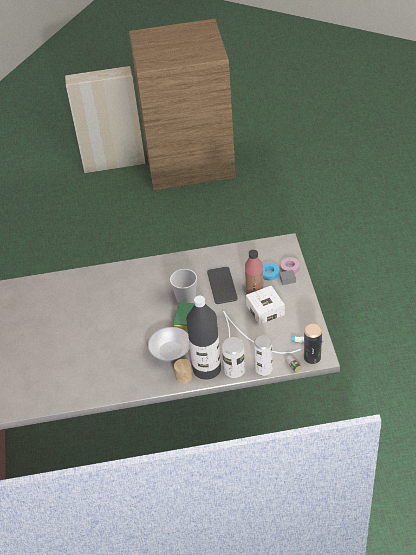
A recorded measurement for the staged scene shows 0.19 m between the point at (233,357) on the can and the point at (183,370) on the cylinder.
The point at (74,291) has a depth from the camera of 3.59 m.
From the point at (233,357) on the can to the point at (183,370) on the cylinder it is 0.19 m.
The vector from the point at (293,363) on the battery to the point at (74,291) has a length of 0.94 m.
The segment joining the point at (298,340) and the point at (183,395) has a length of 0.47 m.
